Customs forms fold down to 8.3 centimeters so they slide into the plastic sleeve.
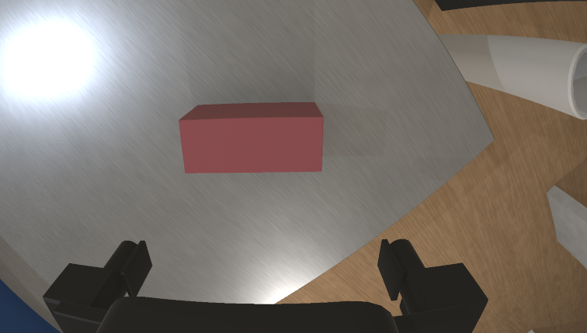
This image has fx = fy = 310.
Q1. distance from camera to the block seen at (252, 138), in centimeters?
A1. Roughly 20.7 centimeters.

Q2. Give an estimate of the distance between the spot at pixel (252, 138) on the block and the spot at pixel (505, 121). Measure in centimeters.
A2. Roughly 105.2 centimeters.

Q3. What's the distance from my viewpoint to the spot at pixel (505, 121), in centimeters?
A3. Roughly 90.4 centimeters.

